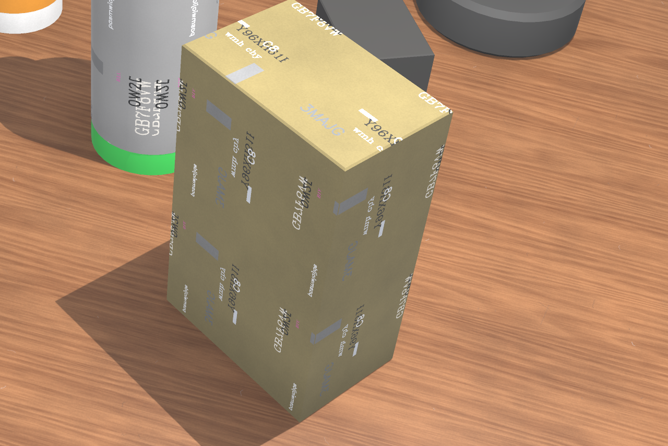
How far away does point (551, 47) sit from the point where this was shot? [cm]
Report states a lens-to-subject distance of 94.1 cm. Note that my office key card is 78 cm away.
94.1 cm
